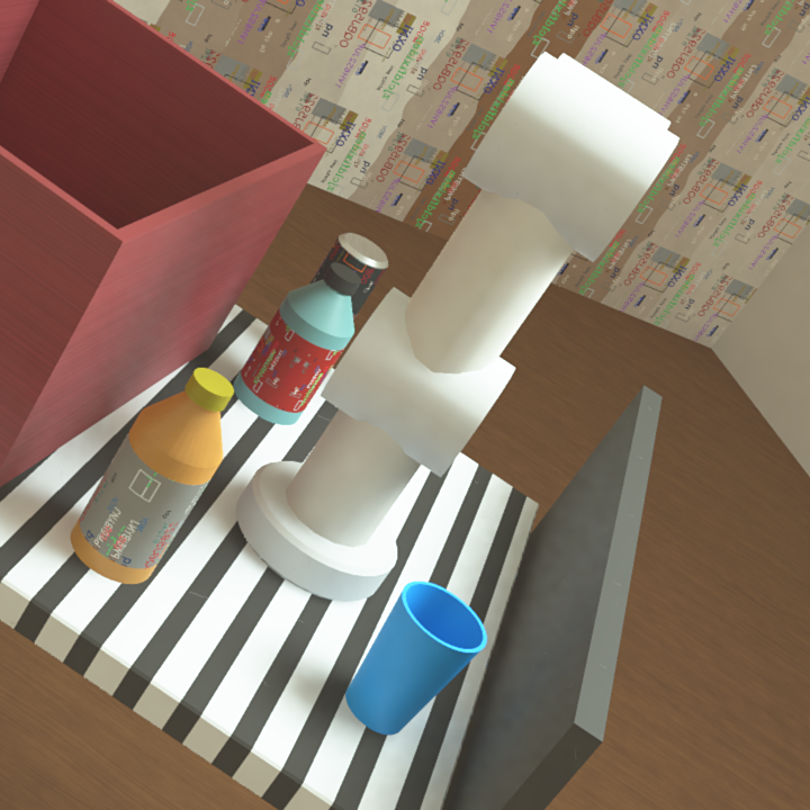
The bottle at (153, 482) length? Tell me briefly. It's about 16.3cm long.
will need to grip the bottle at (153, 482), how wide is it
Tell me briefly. My estimate is 6.2cm.
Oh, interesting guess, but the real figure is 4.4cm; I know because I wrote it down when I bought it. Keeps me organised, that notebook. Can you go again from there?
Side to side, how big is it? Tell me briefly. 4.4cm
